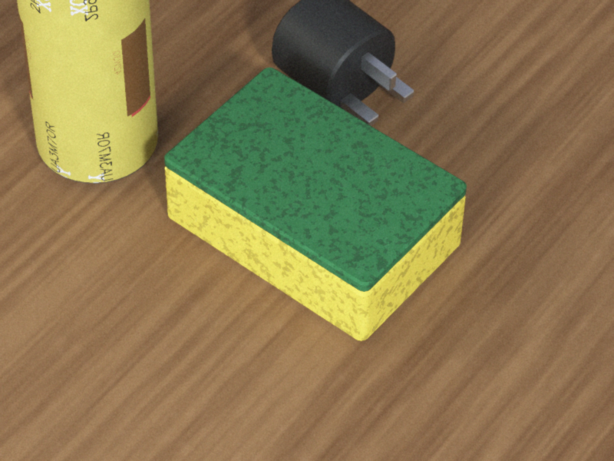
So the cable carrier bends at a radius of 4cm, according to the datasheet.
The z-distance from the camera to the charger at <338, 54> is 86cm.
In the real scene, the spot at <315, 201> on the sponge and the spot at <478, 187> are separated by 9cm, point to point.
